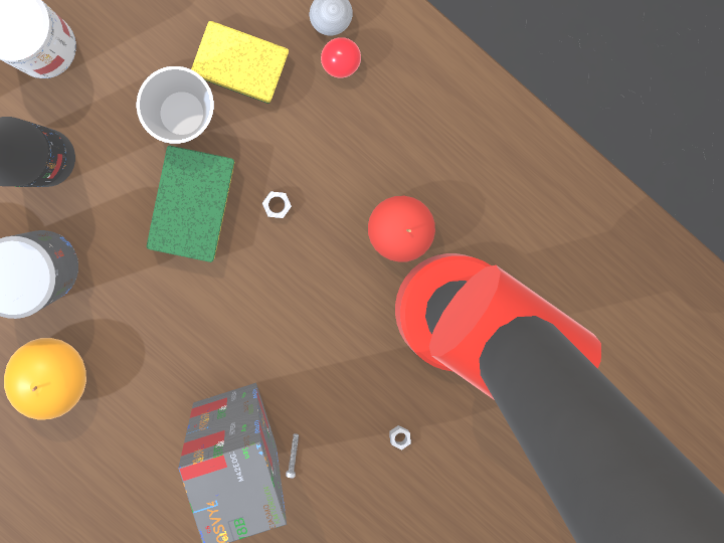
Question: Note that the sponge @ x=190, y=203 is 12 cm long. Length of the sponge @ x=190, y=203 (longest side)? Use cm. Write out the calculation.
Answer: Actual size = 12.0 cm (your figure)
There's nothing to calculate: the length is 12.0 cm.
